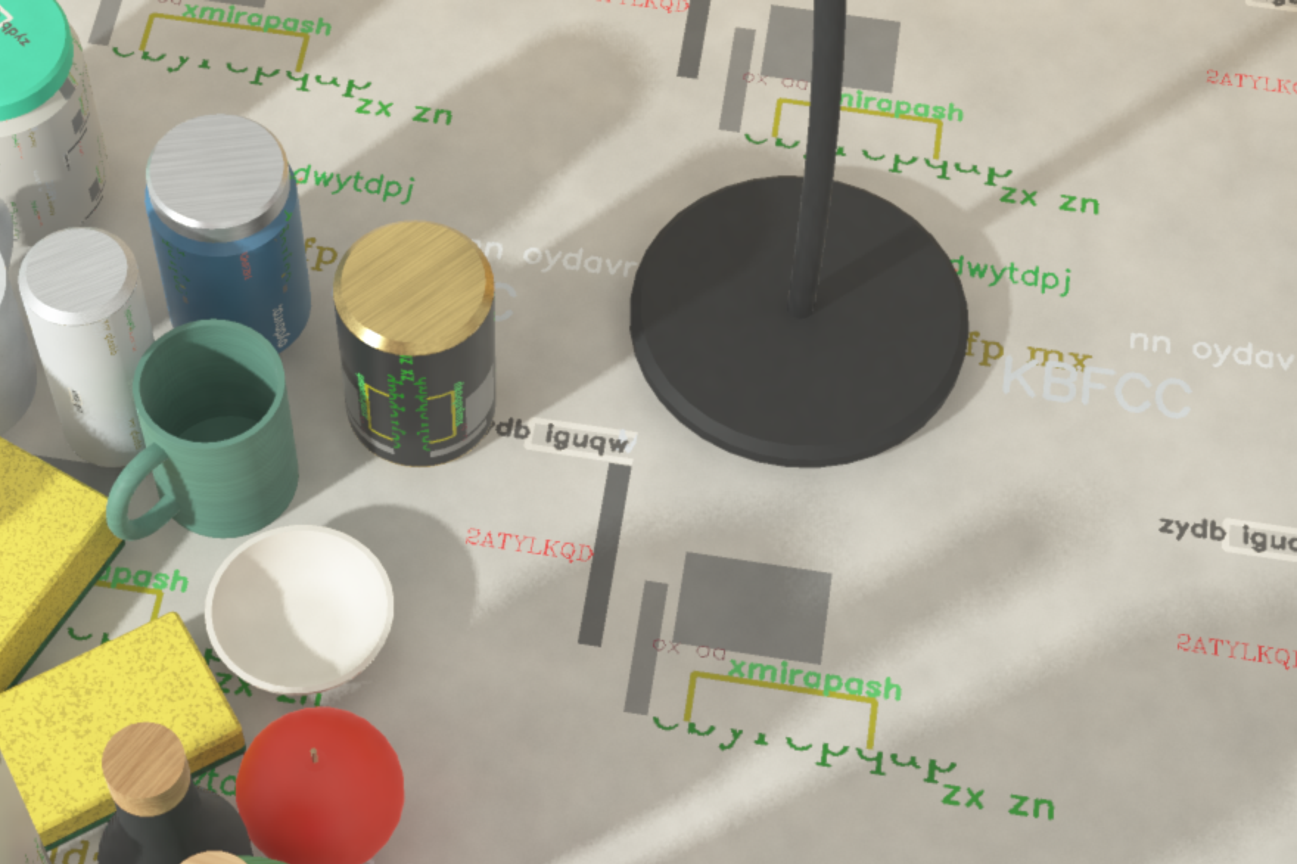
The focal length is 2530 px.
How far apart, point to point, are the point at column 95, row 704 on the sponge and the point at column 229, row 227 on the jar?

~22.6cm

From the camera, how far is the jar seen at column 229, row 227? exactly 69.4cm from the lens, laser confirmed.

69.4cm

